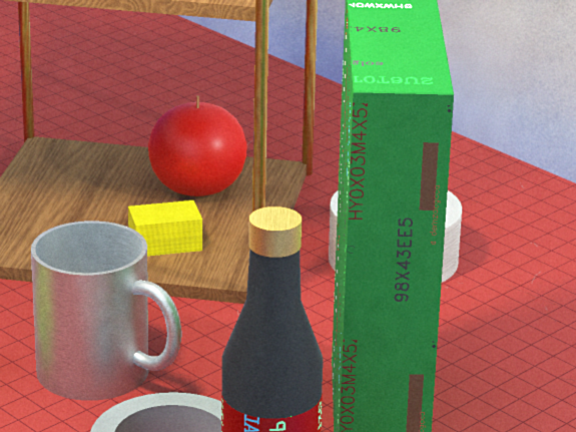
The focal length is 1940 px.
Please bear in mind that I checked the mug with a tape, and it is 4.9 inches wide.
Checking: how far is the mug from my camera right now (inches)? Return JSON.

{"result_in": 63.6}

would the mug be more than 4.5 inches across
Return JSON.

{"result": true}

